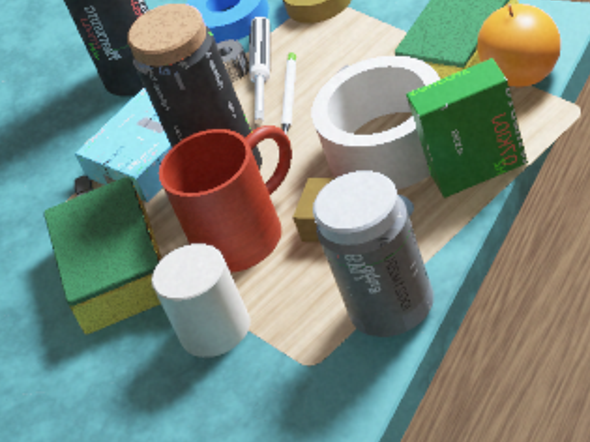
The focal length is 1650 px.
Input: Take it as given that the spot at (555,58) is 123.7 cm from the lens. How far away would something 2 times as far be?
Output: 247.4 cm
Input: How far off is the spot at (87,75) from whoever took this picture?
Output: 143 cm
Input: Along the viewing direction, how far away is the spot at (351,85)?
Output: 125.7 cm
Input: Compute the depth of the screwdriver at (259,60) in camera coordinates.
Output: 135 cm
